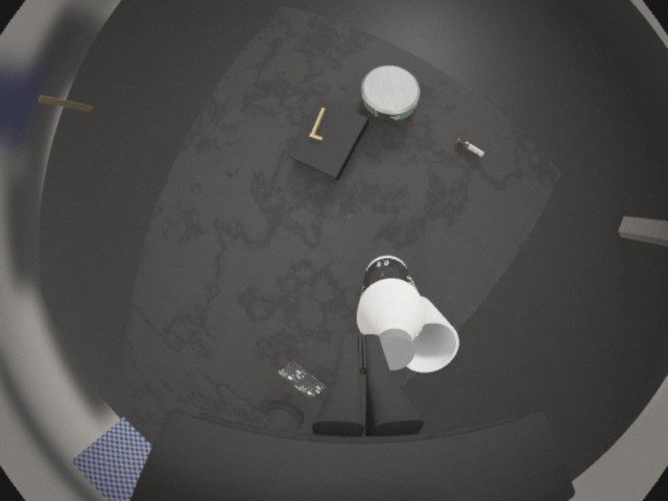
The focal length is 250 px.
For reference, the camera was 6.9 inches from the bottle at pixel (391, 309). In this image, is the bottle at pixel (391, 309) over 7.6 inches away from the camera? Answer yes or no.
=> no
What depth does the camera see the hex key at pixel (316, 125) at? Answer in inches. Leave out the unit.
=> 11.2
